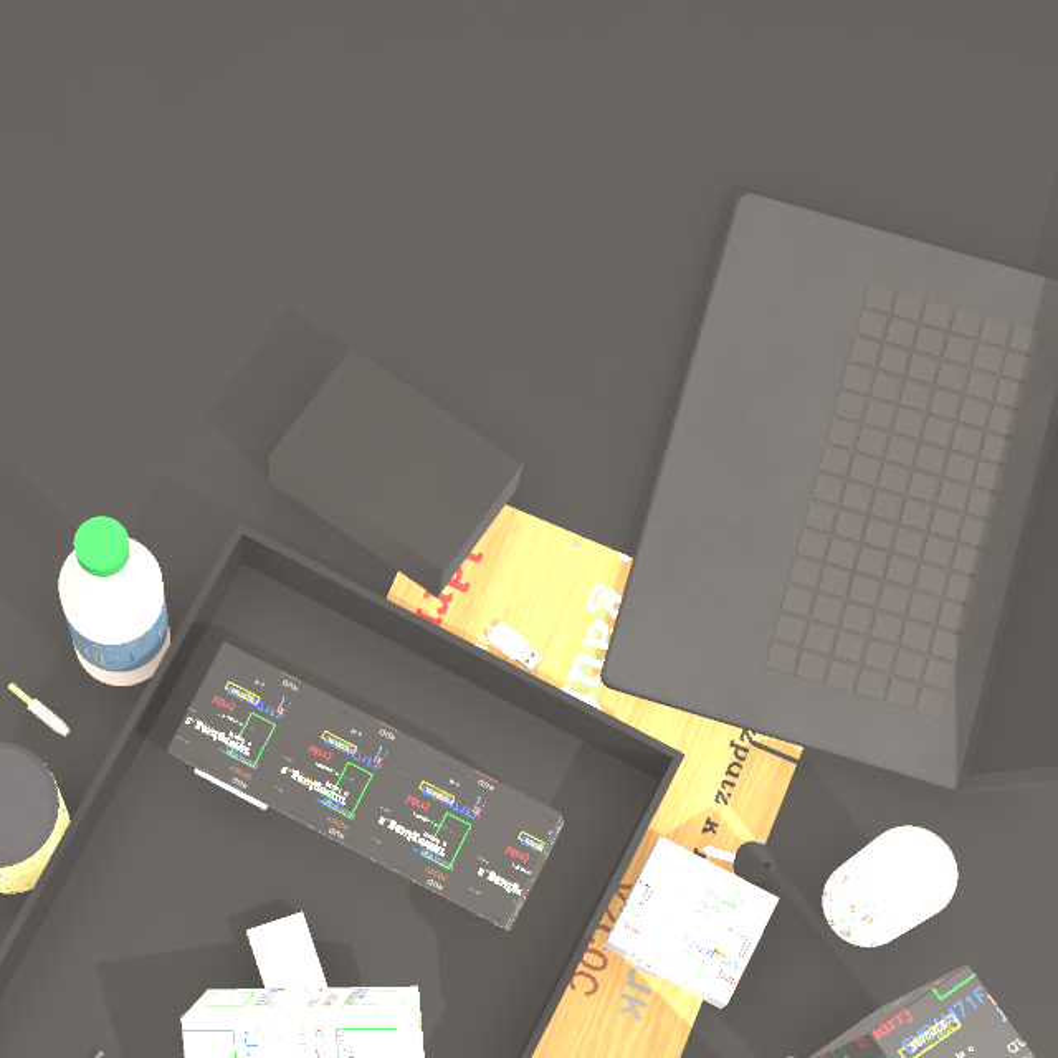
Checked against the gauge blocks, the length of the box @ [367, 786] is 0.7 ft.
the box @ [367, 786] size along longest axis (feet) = 0.7
